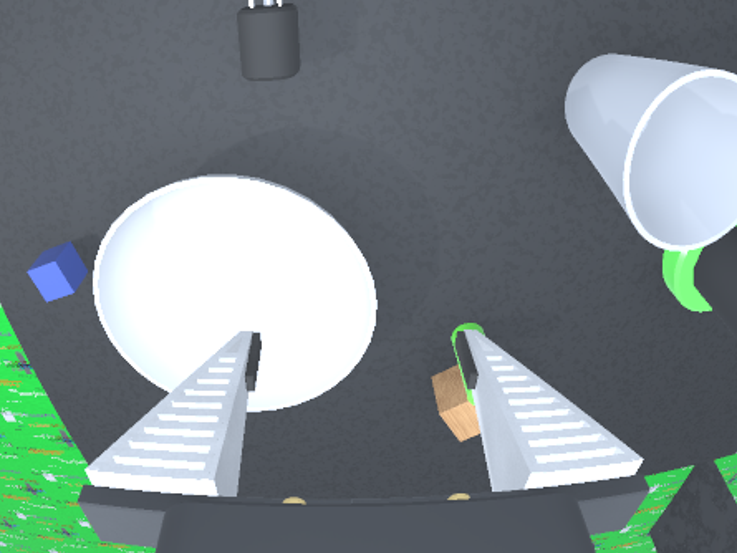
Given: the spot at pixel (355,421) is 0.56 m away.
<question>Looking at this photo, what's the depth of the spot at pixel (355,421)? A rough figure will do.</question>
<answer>0.56 m</answer>
